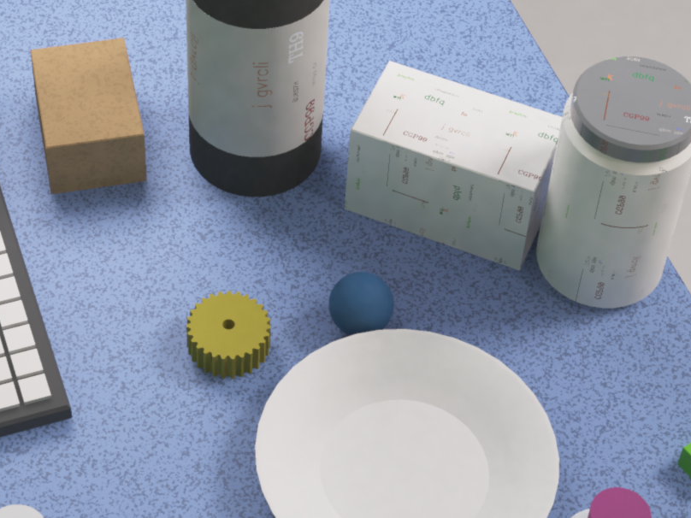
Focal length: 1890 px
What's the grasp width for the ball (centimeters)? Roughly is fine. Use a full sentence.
The span of the ball from edge to edge is 4 cm.
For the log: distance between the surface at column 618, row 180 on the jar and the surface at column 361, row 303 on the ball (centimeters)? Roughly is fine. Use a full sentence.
Between the surface at column 618, row 180 on the jar and the surface at column 361, row 303 on the ball, the distance is 17 cm.
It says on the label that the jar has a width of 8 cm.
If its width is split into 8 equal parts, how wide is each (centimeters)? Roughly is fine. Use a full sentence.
That comes to 1 cm.
